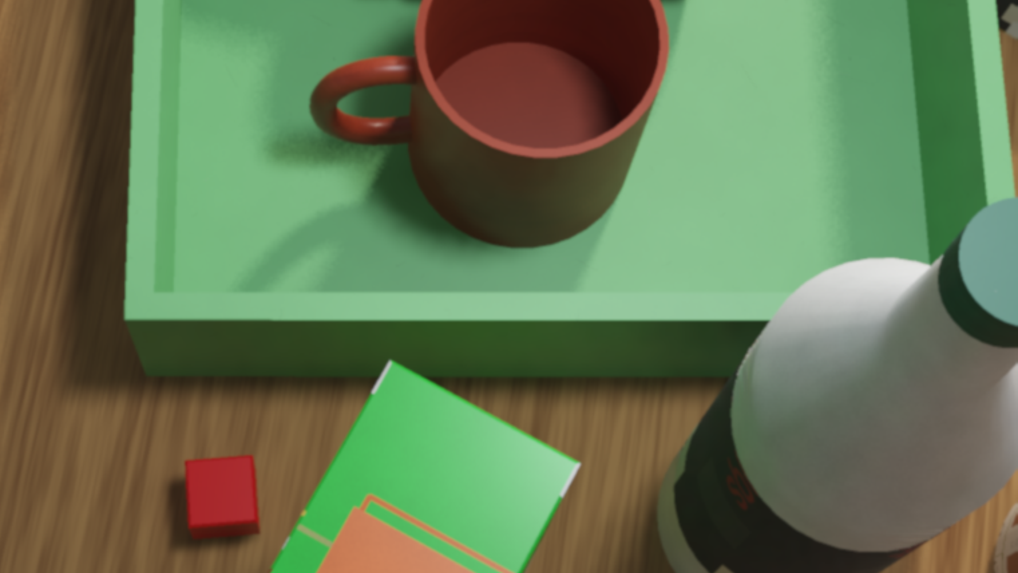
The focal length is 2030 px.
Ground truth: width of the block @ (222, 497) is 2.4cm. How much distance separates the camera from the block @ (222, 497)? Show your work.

Physical size = 2.4 cm (from the question)
Edge pixels: (187, 499), (257, 494)
Apparent size = √((257 − 187)² + (499 − 494)²) = 70 px
Depth = focal length × physical size / apparent size = 2030 × 2.4 / 70 = 69.6 cm
